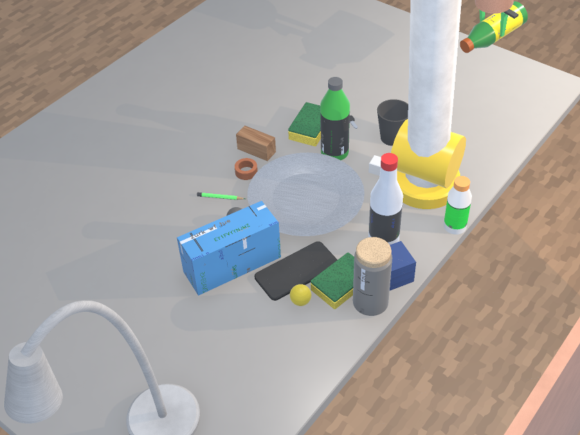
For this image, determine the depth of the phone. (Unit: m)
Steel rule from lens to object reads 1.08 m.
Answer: 1.08 m
